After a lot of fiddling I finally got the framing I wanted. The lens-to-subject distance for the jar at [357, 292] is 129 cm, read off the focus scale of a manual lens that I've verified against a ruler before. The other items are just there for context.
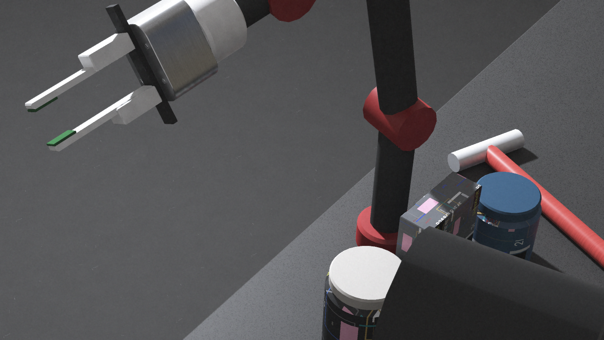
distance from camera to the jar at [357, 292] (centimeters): 129
